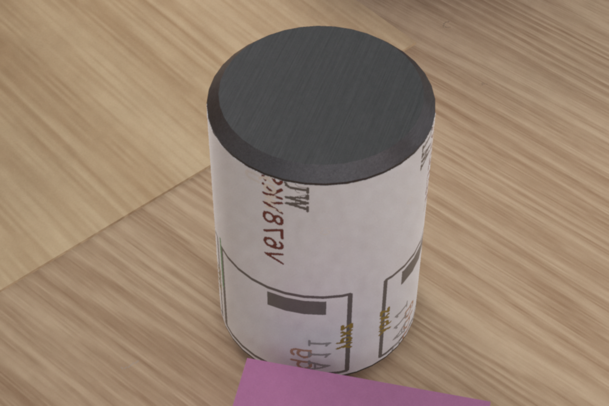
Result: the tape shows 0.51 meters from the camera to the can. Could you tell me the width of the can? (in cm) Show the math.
Distance = 51.0 cm (given)
Endpoints: (212, 187), (425, 209)
Apparent span = sqrt((425 - 212)**2 + (209 - 187)**2) = 214 px
Focal length ~ 1330 px
Actual span = distance * apparent span / focal length = 51.0 * 214 / 1330 = 8.2 cm
